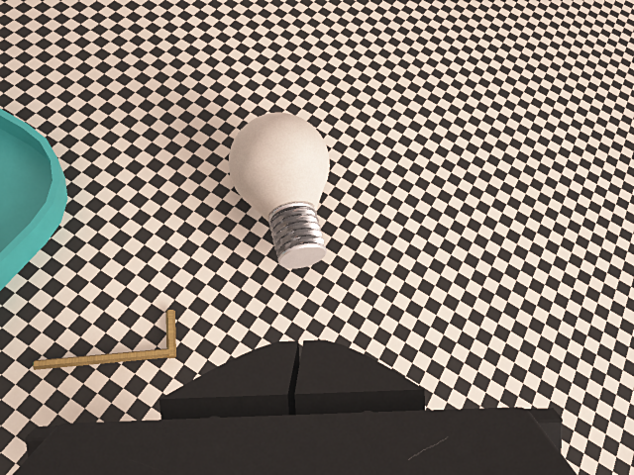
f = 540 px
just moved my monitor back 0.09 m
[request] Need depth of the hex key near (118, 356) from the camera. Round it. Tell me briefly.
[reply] The camera is separated from the hex key near (118, 356) by 0.26 m.
